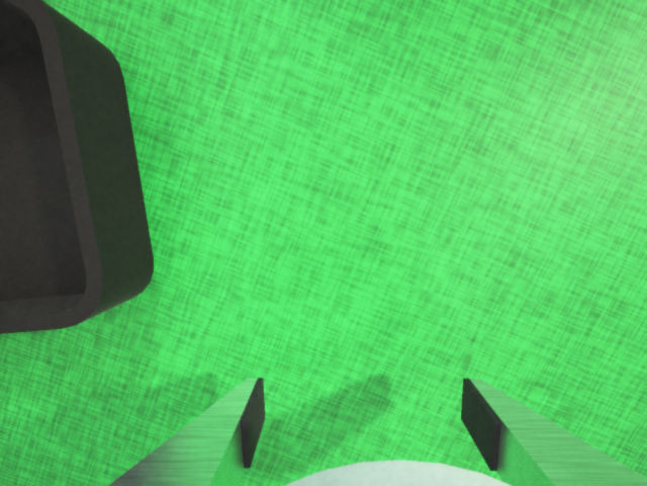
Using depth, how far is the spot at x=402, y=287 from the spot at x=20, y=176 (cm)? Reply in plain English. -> Close to 17.3 cm.
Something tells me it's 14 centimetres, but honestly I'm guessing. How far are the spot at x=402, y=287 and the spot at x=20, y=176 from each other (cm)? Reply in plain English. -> About 17.3 cm, straight-line.
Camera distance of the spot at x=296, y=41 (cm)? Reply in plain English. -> 12 cm from the camera.
